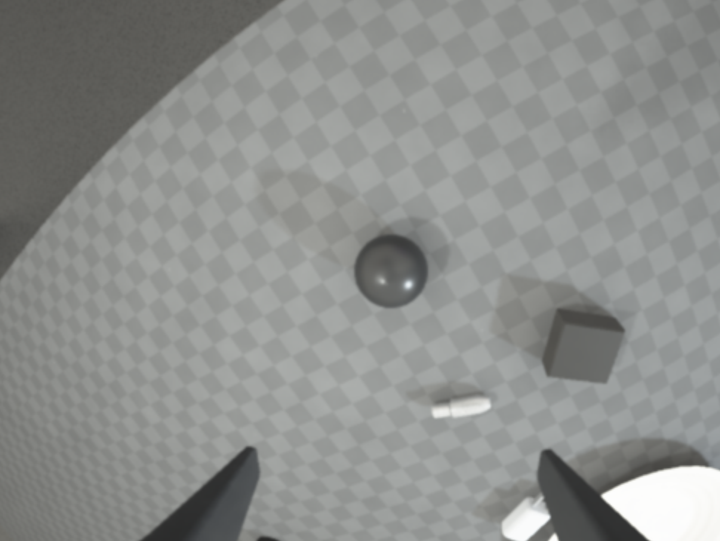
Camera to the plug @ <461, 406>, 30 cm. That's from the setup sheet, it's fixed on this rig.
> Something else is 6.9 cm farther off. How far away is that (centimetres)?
36.9 cm
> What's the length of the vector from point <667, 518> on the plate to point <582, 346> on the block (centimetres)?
23.4 cm
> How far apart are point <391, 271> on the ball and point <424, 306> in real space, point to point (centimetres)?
5.8 cm
